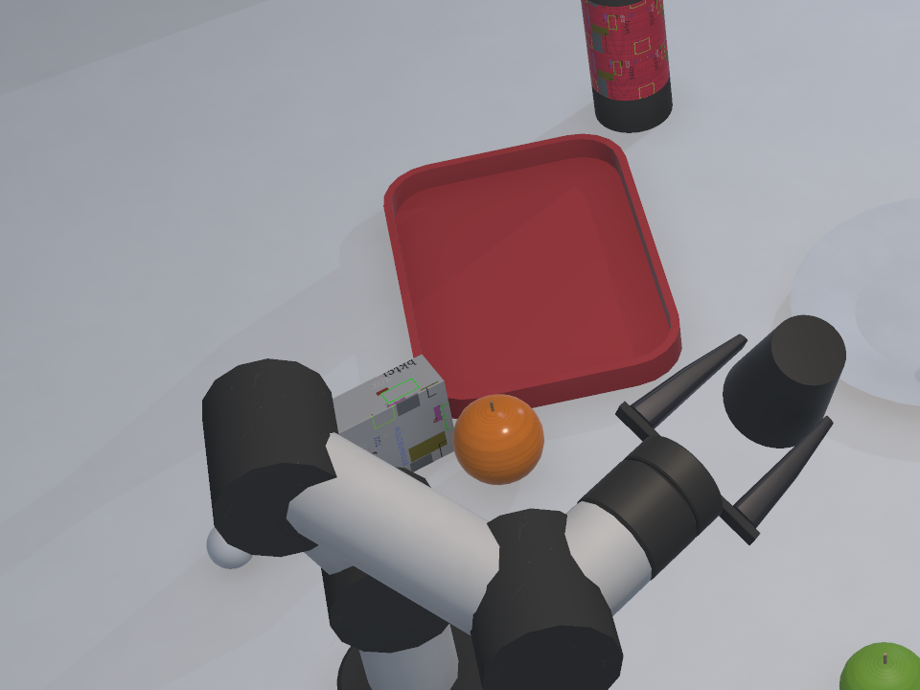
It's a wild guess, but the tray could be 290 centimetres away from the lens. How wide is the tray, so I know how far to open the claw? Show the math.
Depth: about 193.6 cm
Edge pixels: (402, 302), (657, 249)
Span in pixels = sqrt((657 - 402)^2 + (302 - 249)^2) = 260 px
Focal length: about 2170 px
True span = depth * span in pixels / focal length = 193.6 * 260 / 2170 = 23.2 cm
